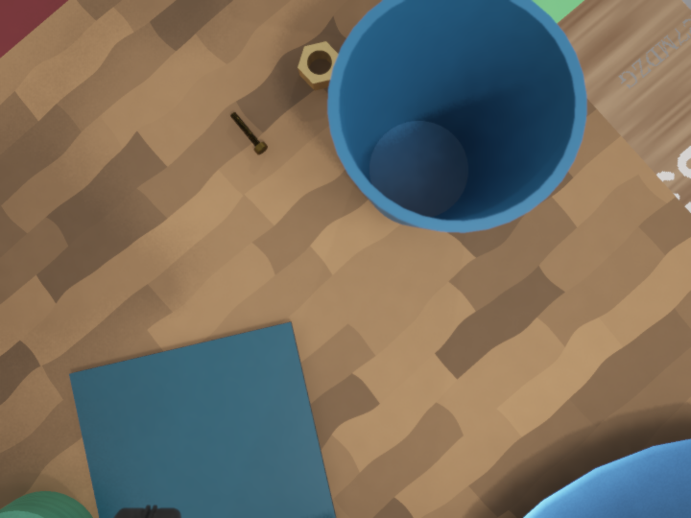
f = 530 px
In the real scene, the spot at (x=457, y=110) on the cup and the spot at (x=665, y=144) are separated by 10cm, point to point.
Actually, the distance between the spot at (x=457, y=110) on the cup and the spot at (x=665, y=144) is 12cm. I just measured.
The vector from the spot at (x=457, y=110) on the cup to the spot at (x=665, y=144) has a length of 12cm.
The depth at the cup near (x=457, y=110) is 25cm.
